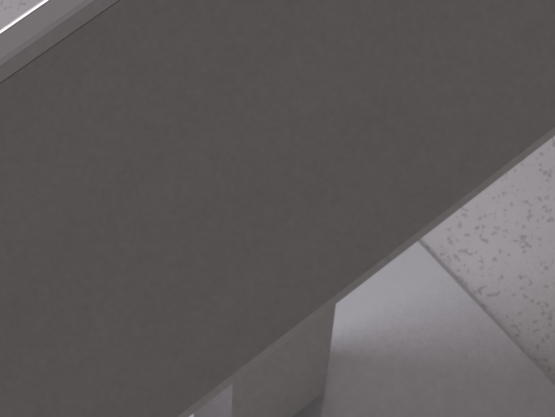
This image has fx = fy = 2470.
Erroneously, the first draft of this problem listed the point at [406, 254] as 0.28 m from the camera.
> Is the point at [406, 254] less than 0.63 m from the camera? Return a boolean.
false
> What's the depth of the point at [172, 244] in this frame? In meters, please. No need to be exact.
0.8
